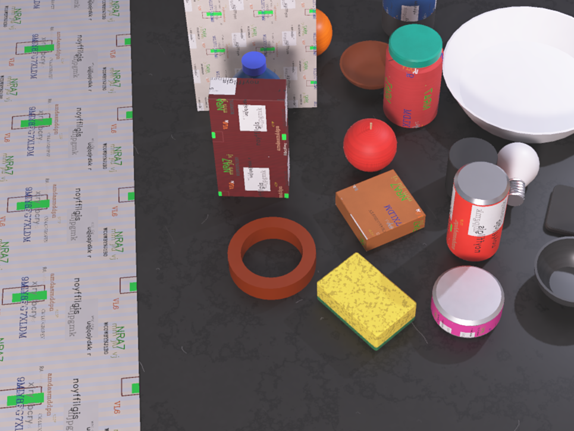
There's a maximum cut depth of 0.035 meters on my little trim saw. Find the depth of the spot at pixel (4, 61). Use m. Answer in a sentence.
The spot at pixel (4, 61) is at a depth of 2.9 meters.

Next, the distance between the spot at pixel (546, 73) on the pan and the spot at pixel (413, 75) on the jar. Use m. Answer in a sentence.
Going straight from the spot at pixel (546, 73) on the pan to the spot at pixel (413, 75) on the jar covers 0.24 meters.

